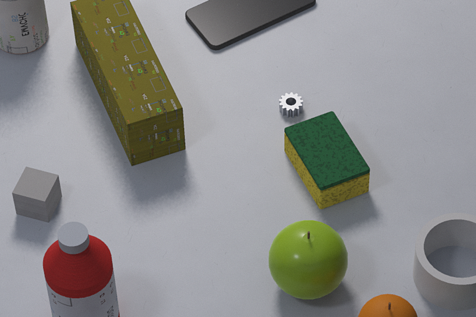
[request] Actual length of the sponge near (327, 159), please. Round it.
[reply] 10 centimetres.
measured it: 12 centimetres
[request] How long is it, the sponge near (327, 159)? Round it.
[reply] 12 centimetres.
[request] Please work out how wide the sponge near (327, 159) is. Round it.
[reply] 8 centimetres.
